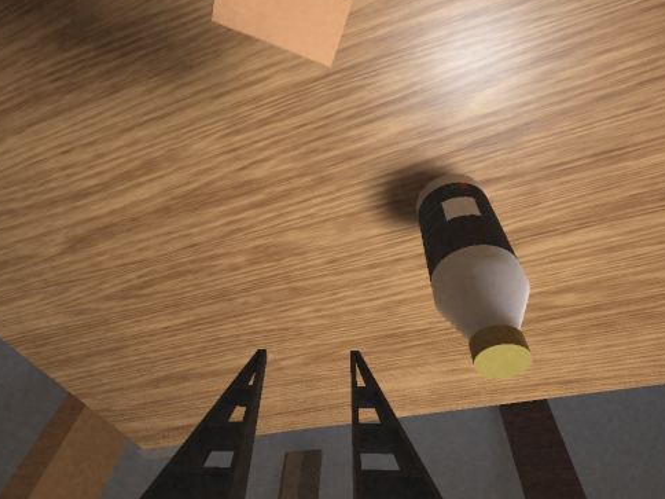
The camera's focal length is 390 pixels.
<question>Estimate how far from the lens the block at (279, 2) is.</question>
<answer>0.21 metres</answer>
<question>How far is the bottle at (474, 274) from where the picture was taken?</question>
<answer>0.23 metres</answer>
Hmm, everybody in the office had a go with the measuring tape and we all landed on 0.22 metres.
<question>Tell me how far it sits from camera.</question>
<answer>0.22 metres</answer>
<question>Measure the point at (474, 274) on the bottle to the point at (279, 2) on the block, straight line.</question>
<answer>0.18 metres</answer>
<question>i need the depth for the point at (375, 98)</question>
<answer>0.28 metres</answer>
